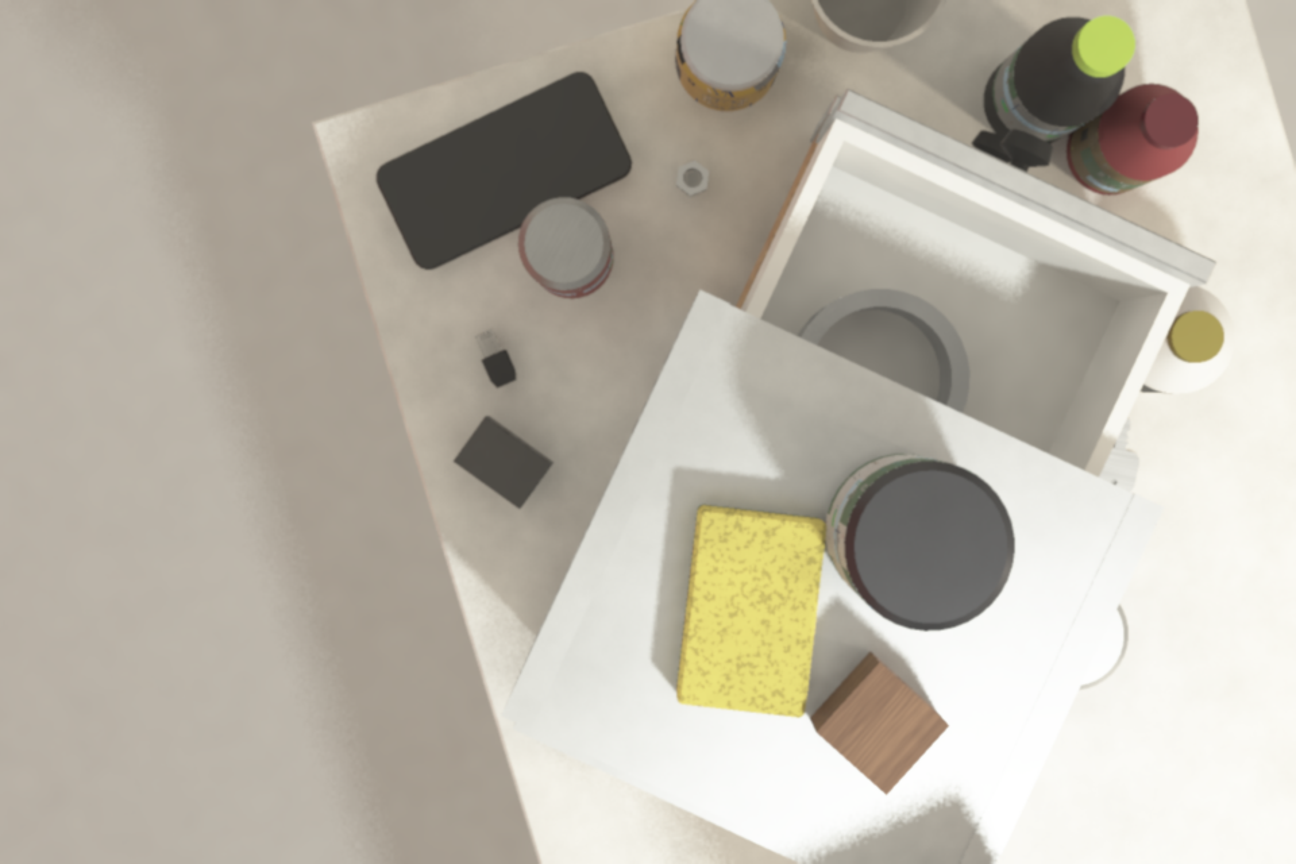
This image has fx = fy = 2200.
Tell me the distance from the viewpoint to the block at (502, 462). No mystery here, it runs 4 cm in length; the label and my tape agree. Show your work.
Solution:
True size ≈ 4.0 cm (your figure)
Edge pixels: (470, 438), (536, 485)
Apparent size = √((536 − 470)² + (485 − 438)²) = 81 px
Depth = focal length × true size ÷ apparent size = 2200 × 4.0 ÷ 81 = 108.6 cm
